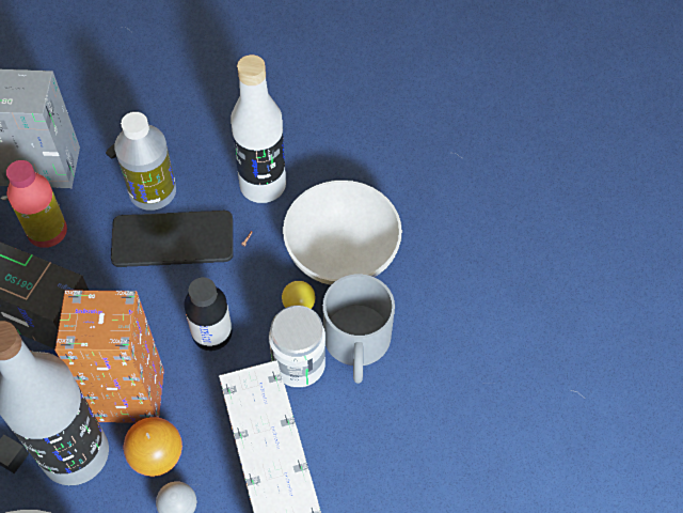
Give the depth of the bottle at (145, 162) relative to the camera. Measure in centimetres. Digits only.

120.9

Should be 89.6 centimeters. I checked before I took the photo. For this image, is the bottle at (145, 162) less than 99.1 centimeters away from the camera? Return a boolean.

true

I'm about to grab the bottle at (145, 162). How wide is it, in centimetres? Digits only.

4.2

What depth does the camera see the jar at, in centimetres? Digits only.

81.4

